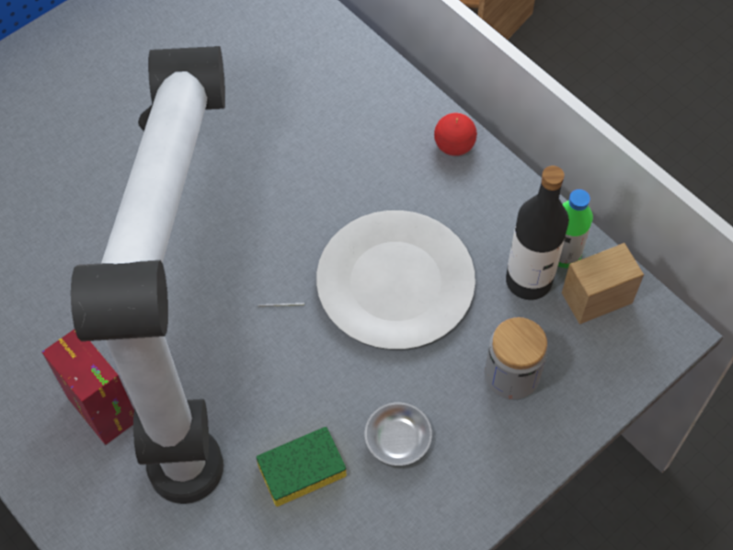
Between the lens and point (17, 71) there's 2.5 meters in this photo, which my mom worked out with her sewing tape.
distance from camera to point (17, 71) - 2.5 meters
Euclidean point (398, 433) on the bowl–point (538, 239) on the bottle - 0.42 meters
